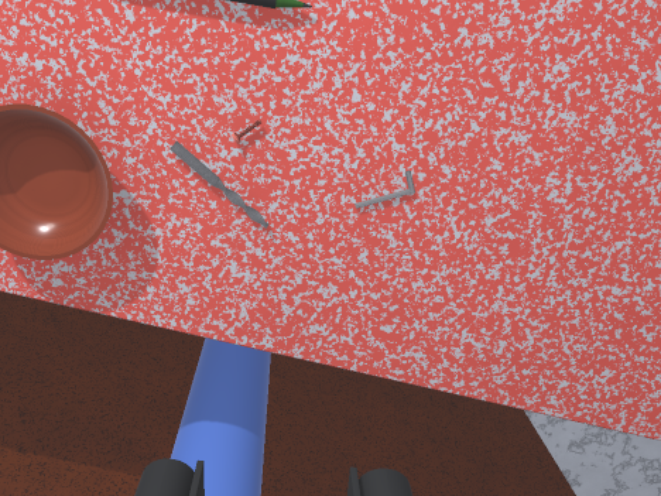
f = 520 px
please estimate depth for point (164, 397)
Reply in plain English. Point (164, 397) sits about 0.818 m away.
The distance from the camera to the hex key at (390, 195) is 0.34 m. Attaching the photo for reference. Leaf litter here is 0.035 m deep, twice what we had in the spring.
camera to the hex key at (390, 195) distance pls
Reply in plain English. You said it's 0.34 m.
